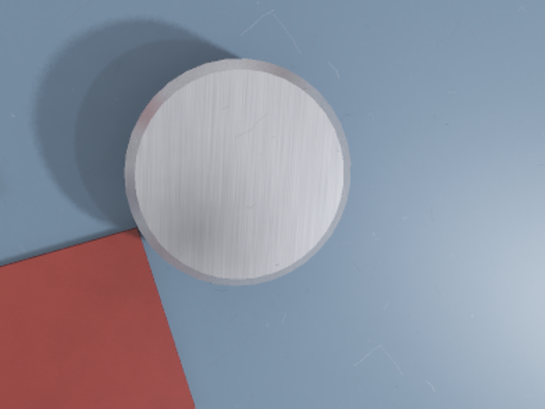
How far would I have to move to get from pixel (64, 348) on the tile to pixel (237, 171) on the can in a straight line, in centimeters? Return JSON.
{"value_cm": 11.2}
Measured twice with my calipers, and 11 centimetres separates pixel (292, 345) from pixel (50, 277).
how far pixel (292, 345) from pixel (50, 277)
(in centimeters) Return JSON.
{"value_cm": 11}
